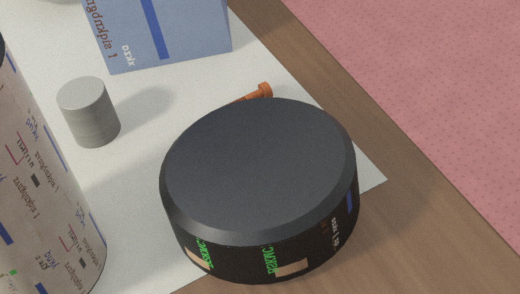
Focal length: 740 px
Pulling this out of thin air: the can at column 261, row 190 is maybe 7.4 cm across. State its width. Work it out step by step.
Distance from the camera ≈ 30.6 cm
Opposite edges: (170, 221), (355, 159)
Size in pixels = sqrt((355 - 170)^2 + (221 - 159)^2) = 195 px
Real size = distance from the camera * size in pixels / focal length = 30.6 * 195 / 740 = 8.1 cm
